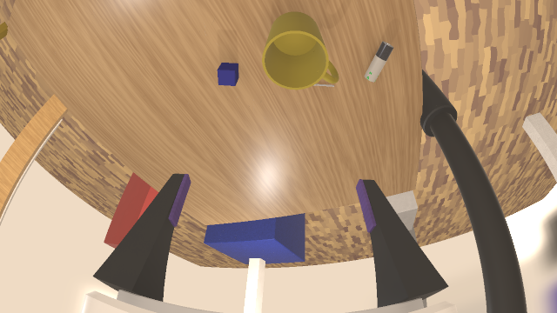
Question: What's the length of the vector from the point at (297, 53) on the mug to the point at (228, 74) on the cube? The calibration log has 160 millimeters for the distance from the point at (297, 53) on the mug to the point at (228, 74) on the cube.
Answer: It's 160 millimeters, as stated.

